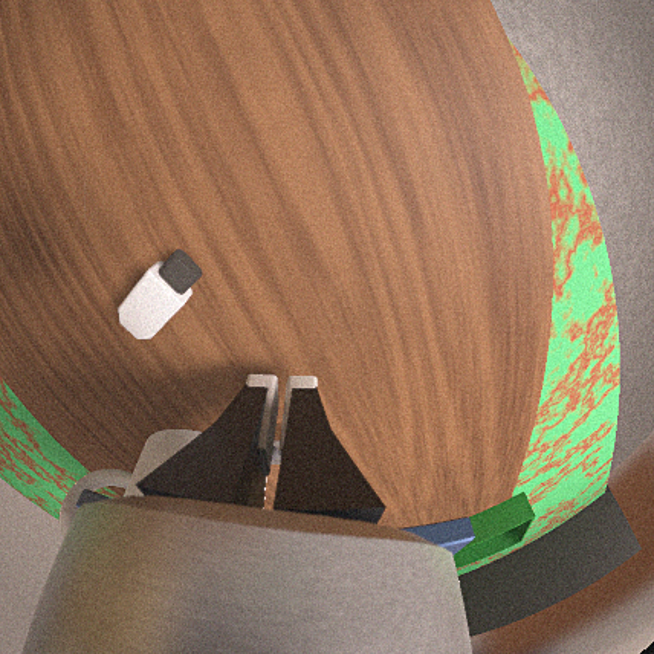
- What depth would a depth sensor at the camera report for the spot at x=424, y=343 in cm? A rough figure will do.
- 11cm
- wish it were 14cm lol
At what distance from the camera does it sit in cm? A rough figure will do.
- 11cm
